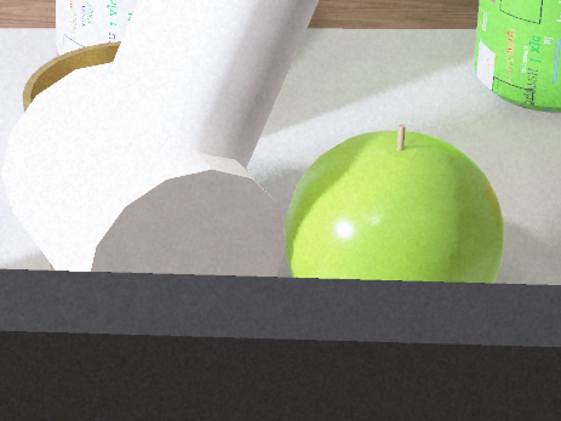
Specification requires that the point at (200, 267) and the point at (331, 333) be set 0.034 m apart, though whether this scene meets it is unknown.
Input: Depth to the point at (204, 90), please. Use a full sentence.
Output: Measured from the camera, the point at (204, 90) is 0.81 m away.
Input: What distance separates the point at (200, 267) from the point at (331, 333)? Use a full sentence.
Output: As the crow flies, the point at (200, 267) to the point at (331, 333) is 0.339 m.
